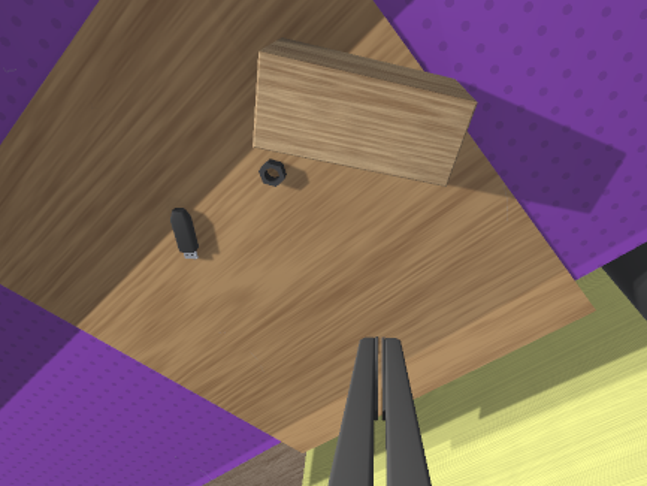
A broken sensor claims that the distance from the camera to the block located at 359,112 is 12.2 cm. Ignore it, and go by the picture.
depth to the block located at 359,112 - 14.9 cm
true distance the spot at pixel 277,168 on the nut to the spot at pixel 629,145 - 19.6 cm
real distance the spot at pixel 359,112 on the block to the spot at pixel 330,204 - 8.5 cm
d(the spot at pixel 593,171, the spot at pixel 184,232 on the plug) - 24.5 cm
